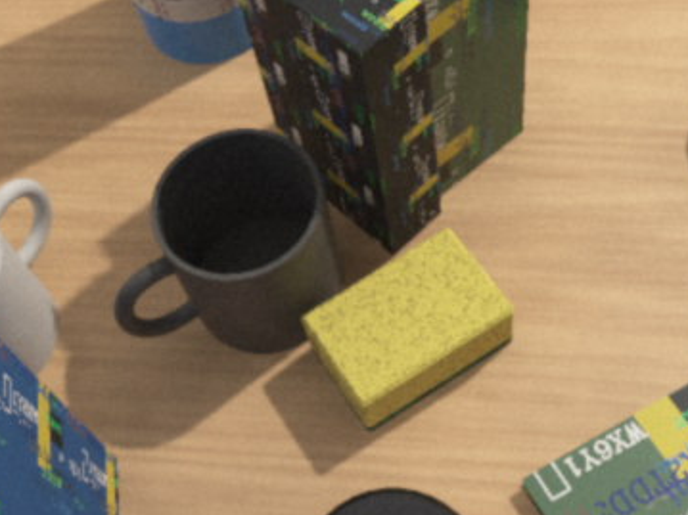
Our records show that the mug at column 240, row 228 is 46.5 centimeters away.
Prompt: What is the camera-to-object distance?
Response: Based on your figure, 46.5 centimeters.

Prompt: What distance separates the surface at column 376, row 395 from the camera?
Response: That's 39.5 centimeters.

